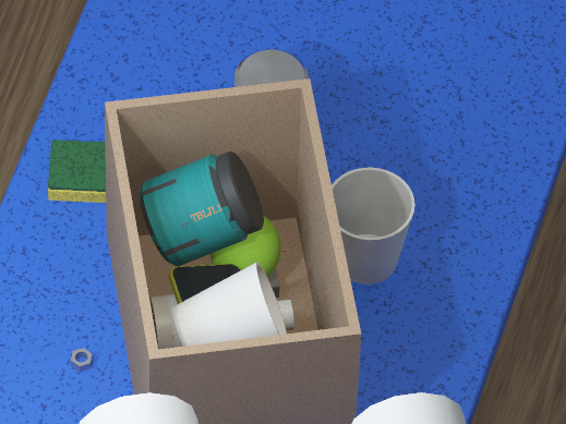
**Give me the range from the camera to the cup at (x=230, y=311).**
approximately 4.76 m

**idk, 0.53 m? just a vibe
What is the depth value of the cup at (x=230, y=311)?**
approximately 4.76 m

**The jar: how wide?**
approximately 0.11 m

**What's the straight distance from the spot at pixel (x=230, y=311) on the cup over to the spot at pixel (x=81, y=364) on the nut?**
approximately 0.22 m

